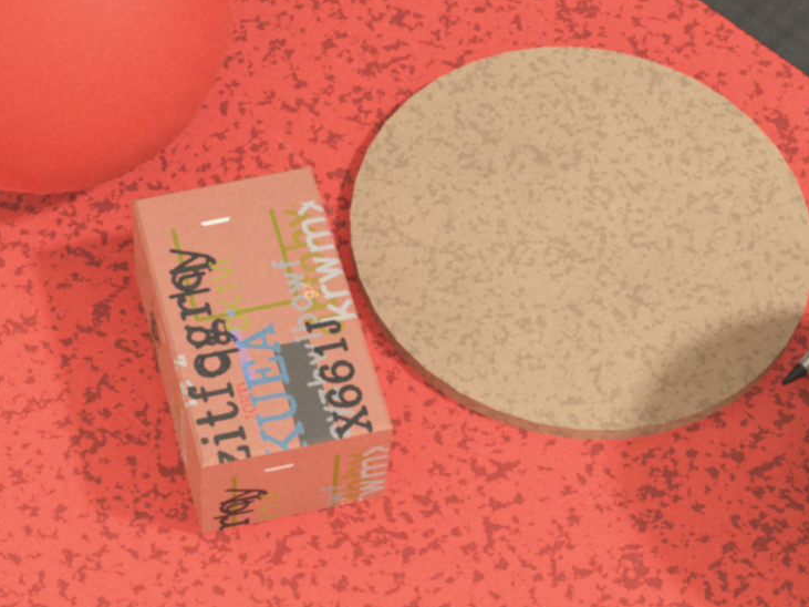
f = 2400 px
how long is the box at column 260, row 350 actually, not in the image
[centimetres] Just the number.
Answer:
6.6
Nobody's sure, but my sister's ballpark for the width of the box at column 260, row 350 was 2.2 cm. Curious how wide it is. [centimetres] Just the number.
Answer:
3.9
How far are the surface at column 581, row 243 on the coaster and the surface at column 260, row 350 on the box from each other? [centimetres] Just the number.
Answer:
8.1
